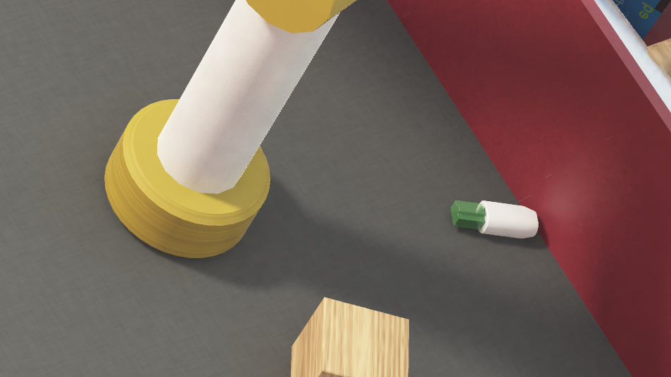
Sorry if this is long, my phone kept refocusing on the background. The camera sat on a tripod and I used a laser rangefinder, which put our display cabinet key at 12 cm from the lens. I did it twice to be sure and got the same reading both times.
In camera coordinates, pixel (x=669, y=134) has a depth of 161 cm.
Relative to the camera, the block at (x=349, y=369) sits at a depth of 155 cm.
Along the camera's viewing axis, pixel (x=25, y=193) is 159 cm out.
